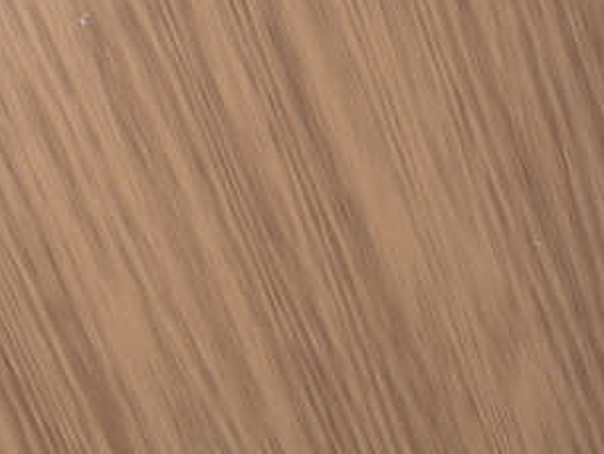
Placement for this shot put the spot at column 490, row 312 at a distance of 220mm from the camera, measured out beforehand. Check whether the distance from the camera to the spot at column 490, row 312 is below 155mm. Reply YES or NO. NO
